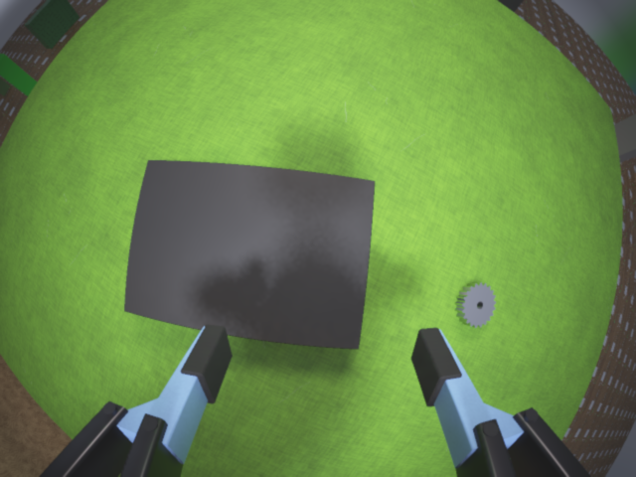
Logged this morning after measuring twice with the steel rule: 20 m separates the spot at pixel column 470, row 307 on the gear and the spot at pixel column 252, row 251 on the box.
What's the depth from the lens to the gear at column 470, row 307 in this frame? About 22 cm.
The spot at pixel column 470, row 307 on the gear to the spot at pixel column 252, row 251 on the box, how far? Roughly 20 cm. The 20 m figure must have the wrong number or unit.
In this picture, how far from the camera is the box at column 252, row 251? About 20 cm.
